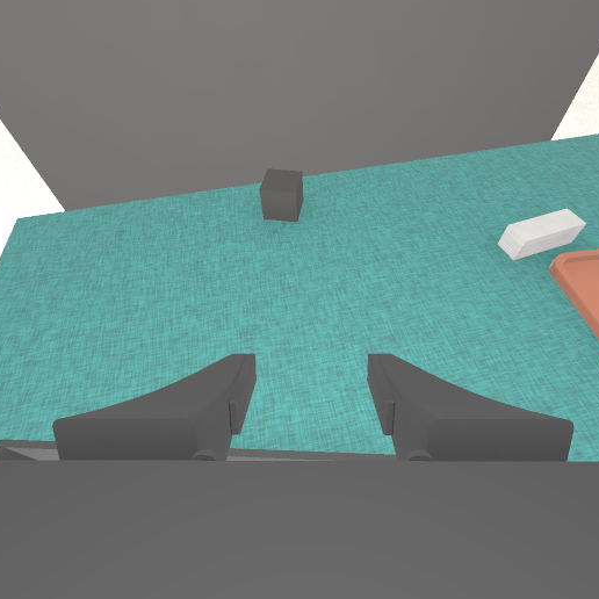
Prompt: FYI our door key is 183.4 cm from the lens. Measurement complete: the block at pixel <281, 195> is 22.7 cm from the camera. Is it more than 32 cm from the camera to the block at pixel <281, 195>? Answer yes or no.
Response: No.

